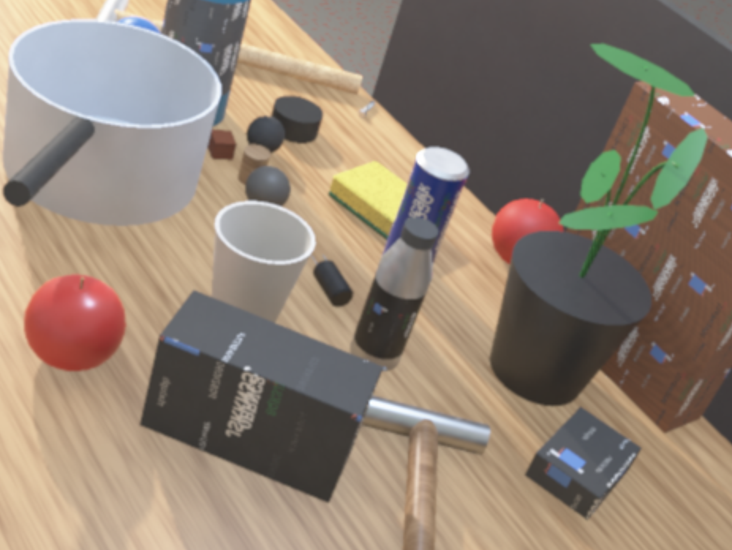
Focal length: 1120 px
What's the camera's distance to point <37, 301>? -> Approximately 88.8 centimeters
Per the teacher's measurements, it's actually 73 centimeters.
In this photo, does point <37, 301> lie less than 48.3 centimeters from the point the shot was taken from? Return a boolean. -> False
